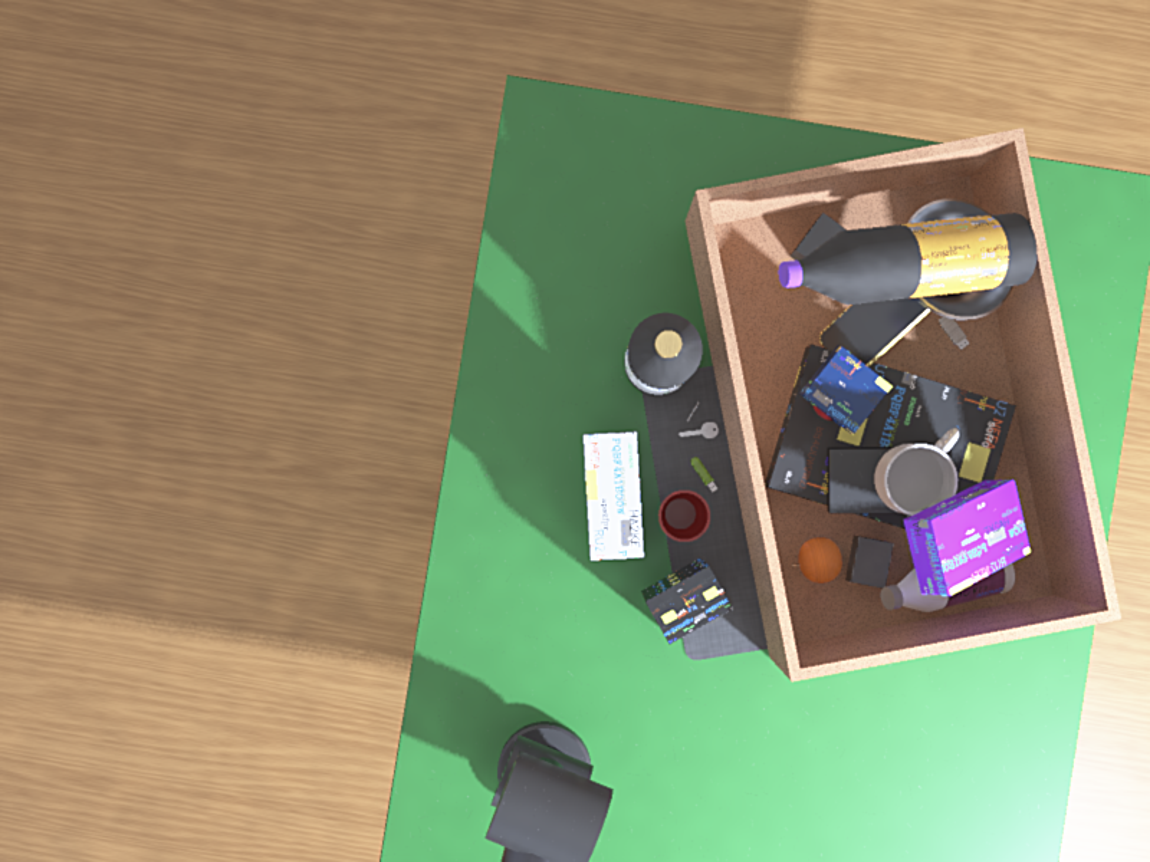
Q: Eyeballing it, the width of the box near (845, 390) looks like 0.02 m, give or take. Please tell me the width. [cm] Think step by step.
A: Distance ≈ 187.9 cm
Opposite edges: (820, 369), (871, 410)
Apparent size = √((871 − 820)² + (410 − 369)²) = 65 px
Focal length ≈ 1480 px
True size = distance × apparent size / focal length = 187.9 × 65 / 1480 = 8.3 cm
